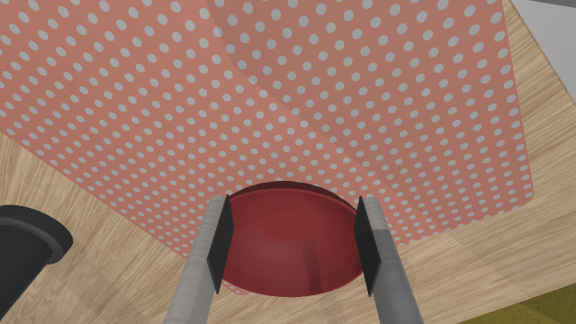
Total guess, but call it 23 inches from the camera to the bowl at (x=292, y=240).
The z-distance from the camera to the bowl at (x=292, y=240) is 12.6 inches.
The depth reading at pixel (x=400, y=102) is 8.5 inches.
